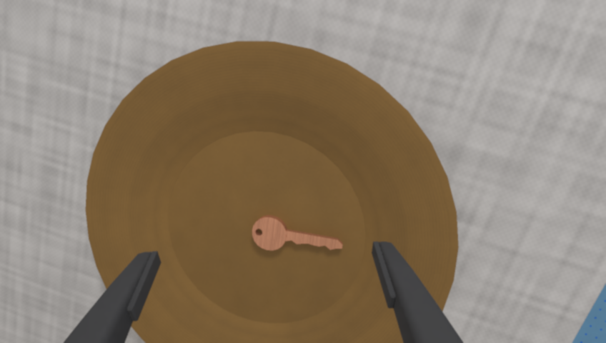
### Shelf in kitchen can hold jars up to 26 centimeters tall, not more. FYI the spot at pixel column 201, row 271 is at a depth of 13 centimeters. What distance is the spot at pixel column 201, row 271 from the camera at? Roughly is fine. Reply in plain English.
The spot at pixel column 201, row 271 is at a depth of 13 centimeters.

